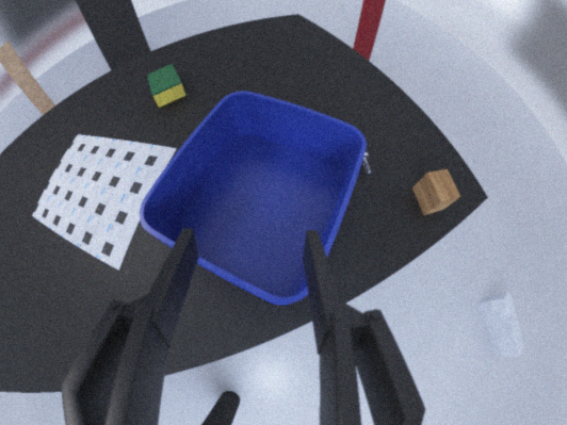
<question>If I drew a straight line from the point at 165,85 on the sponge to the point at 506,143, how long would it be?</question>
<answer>approx. 105.8 inches</answer>
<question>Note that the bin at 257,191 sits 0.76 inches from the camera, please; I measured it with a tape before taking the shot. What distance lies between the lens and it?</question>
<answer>About 12.4 inches, going by the photo. Is 0.76 inches a typo?</answer>
